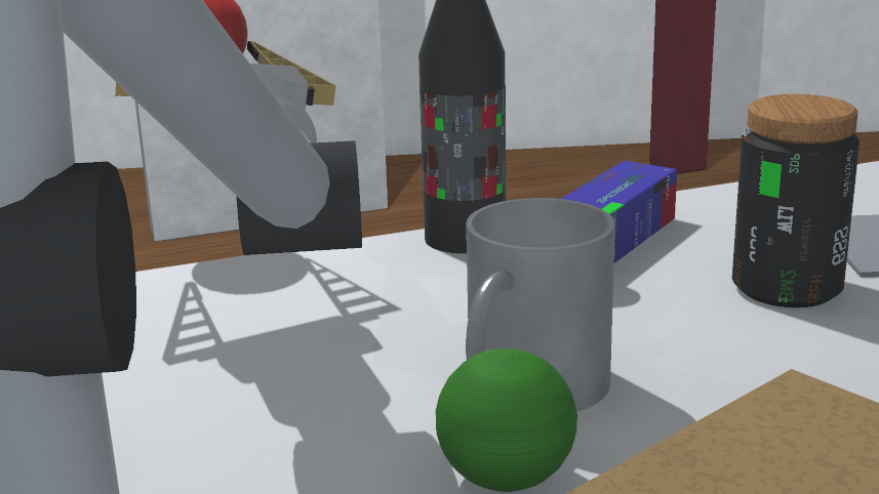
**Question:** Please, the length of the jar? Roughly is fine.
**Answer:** 5 inches

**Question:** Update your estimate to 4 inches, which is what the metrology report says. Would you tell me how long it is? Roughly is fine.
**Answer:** 4 inches

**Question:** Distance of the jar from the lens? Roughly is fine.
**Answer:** 22 inches

